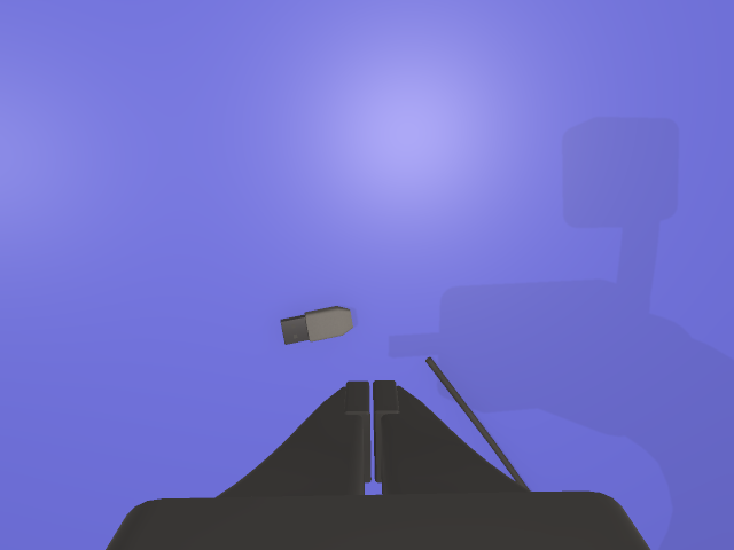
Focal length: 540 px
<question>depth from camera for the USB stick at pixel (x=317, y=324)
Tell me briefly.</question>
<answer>25.9 centimeters.</answer>
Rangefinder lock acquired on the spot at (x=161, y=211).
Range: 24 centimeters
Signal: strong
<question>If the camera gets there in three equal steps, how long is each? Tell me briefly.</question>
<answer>That would be 8 centimeters.</answer>
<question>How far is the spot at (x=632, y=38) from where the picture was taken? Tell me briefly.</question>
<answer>The camera is 26.8 centimeters from the spot at (x=632, y=38).</answer>
